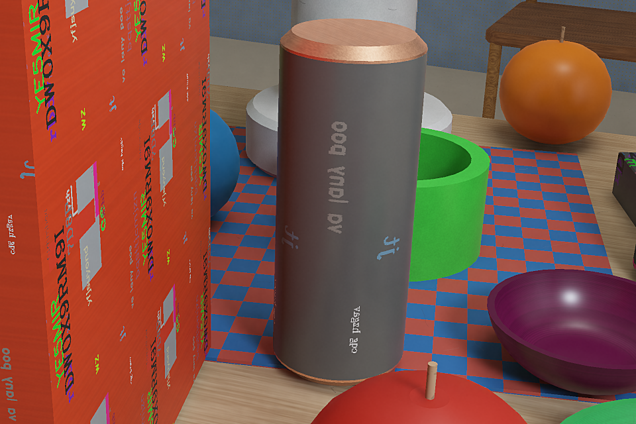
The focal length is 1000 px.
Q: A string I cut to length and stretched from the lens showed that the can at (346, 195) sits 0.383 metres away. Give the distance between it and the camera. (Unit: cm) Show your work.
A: Depth ~ 38.3 cm (from the question)
There's nothing to calculate: the depth is 38.3 cm.
